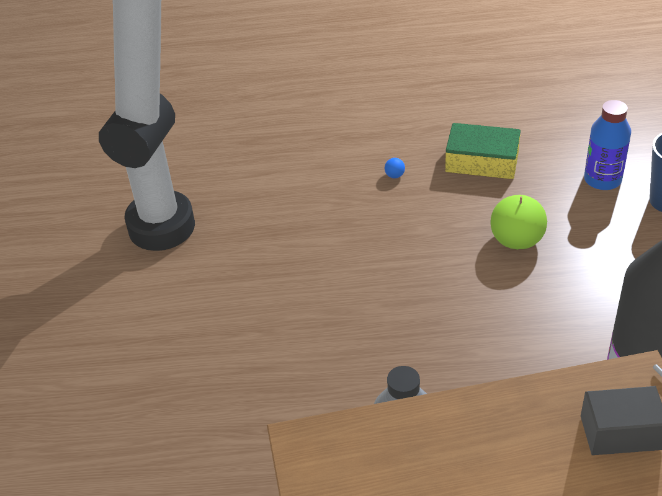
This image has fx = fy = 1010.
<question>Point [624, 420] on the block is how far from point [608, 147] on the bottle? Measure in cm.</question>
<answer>approximately 67.7 cm</answer>
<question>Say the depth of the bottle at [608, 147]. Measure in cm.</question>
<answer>approximately 128.1 cm</answer>
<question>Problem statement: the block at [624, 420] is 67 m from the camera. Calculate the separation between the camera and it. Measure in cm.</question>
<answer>That 67 m doesn't fit this picture. I'd estimate 66.7 cm.</answer>
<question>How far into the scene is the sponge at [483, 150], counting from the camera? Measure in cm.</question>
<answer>approximately 133.9 cm</answer>
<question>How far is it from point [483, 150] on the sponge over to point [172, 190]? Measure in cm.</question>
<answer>approximately 41 cm</answer>
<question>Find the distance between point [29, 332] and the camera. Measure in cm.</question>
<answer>approximately 121.2 cm</answer>
